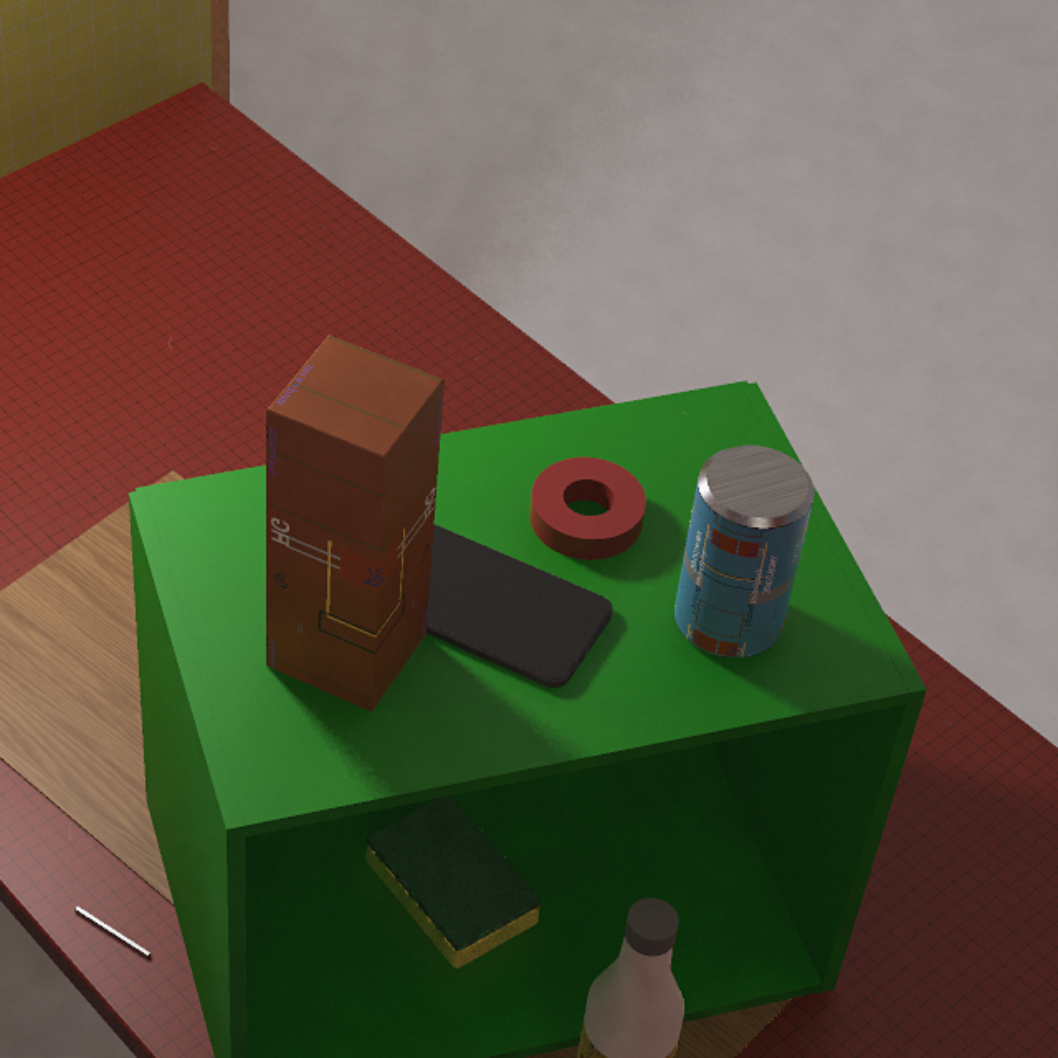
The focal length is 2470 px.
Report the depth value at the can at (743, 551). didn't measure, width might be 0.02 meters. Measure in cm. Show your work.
Physical span ~ 6.4 cm
Endpoints: (687, 539), (797, 564)
Span in the image = sqrt((797 - 687)**2 + (564 - 539)**2) = 113 px
Distance from the camera = focal length * physical span / span in the image = 2470 * 6.4 / 113 = 139.9 cm
